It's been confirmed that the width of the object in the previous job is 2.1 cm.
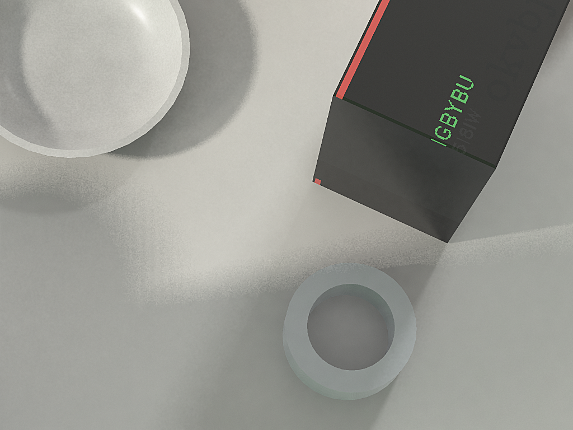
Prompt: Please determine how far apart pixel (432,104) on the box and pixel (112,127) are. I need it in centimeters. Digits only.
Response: 14.2

